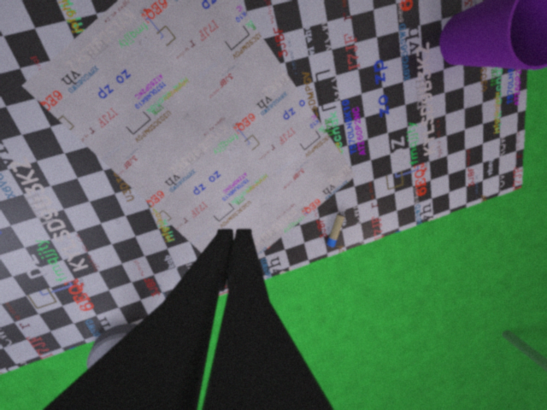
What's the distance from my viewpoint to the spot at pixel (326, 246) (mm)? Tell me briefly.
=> Estimated at 426 mm.
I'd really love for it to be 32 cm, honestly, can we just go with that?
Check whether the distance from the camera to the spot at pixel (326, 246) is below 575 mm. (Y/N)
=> Y
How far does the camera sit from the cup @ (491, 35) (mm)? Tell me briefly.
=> Close to 295 mm.
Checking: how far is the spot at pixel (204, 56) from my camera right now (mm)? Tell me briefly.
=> Close to 319 mm.
